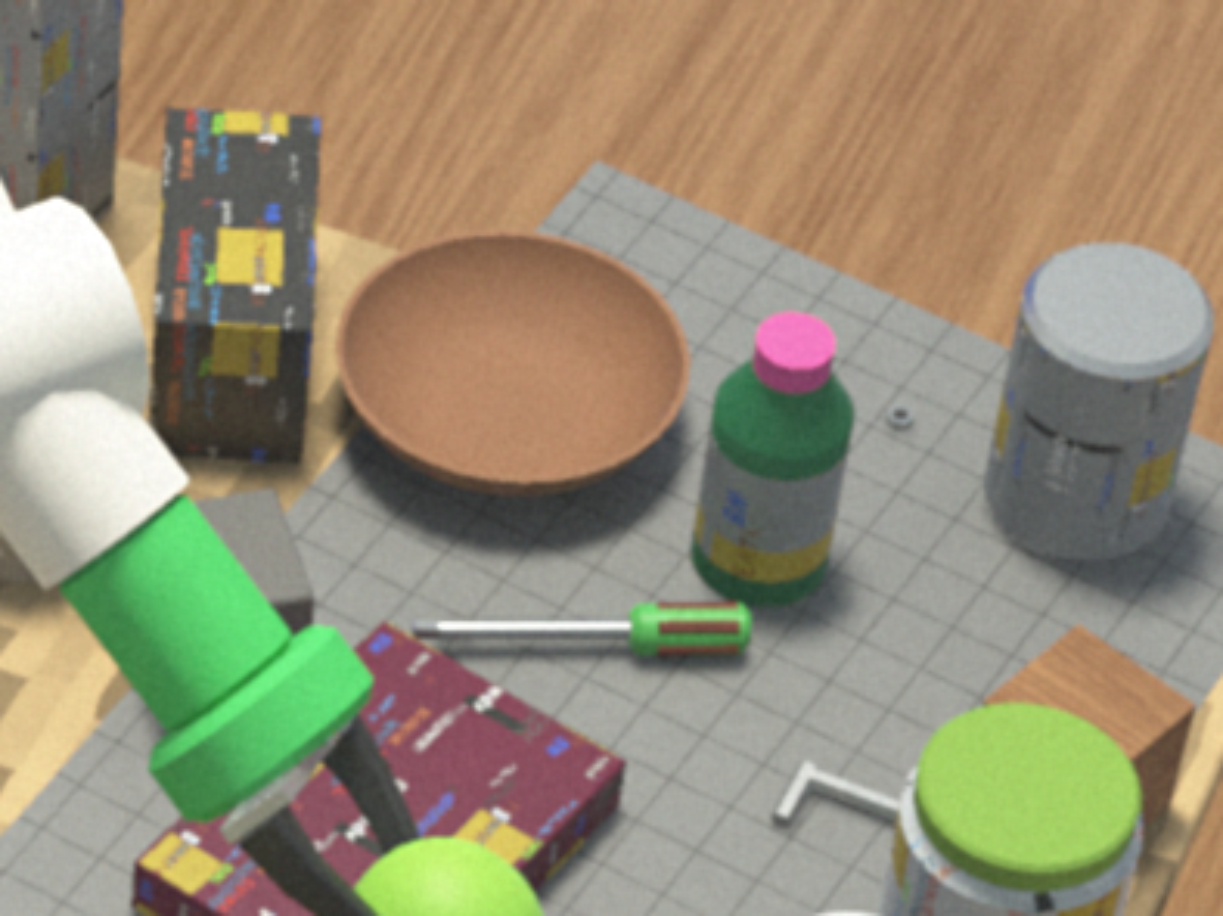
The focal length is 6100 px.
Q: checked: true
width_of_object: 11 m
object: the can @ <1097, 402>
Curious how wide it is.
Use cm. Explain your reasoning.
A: 11 m can't be right, so I'll go by the picture.
Depth: about 235.4 cm
Edges: (1003, 381), (1191, 423)
Size in the image = sqrt((1191 - 1003)^2 + (423 - 381)^2) = 193 px
Physical size = depth * size in the image / focal length = 235.4 * 193 / 6100 = 7.4 cm
